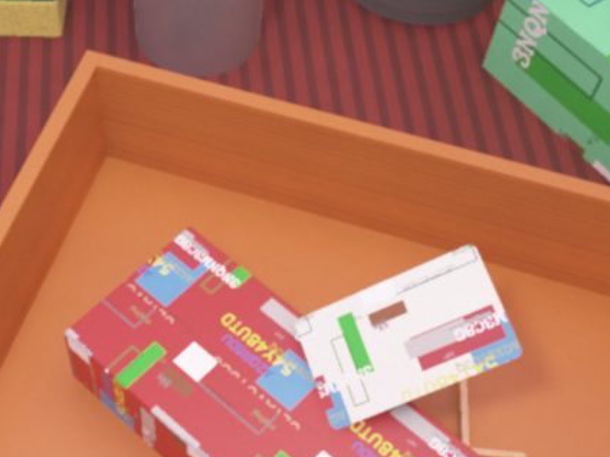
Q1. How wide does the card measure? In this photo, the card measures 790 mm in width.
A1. About 53 mm, going by the photo. Is 790 mm a typo?

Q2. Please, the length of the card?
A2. Roughly 86 mm.

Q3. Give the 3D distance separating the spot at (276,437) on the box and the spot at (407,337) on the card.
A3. Around 71 mm, point to point.

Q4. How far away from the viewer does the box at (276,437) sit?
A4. The depth is 429 mm.

